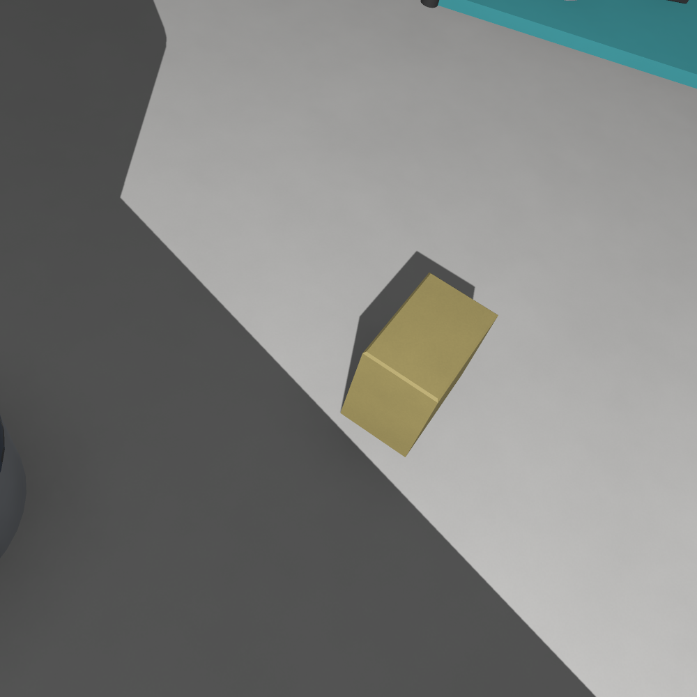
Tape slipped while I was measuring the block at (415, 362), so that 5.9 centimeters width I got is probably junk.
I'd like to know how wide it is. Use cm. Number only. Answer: 3.7
